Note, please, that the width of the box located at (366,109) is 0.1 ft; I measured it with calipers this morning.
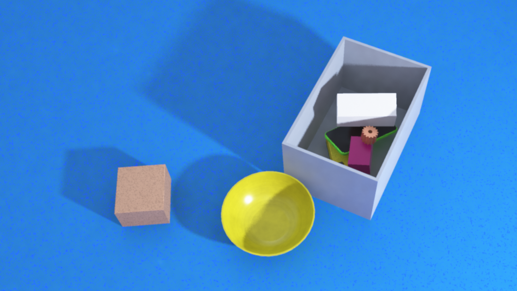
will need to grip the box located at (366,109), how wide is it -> 0.1 ft
